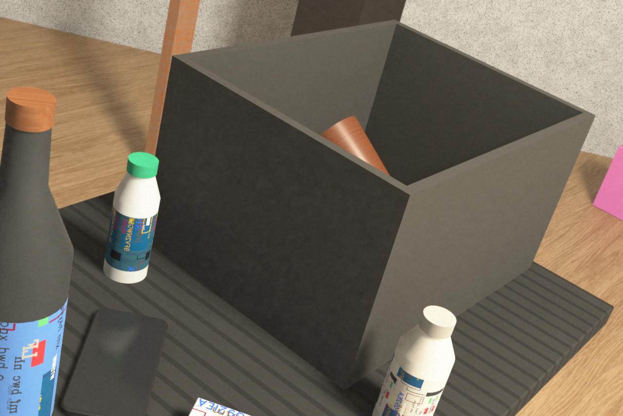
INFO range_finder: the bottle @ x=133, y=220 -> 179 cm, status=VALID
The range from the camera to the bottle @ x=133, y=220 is 179 cm.
